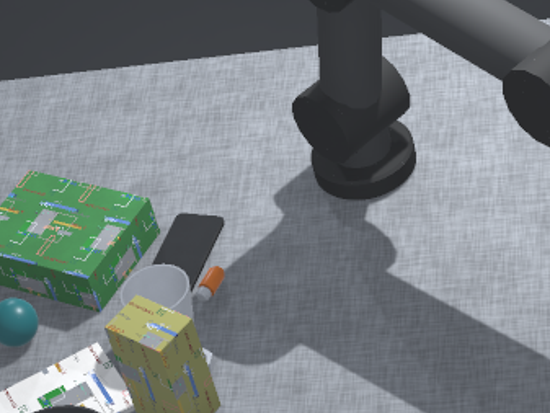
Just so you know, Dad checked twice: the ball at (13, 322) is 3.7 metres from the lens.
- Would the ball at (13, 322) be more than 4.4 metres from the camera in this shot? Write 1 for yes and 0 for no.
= 0
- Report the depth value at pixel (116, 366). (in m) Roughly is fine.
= 3.7
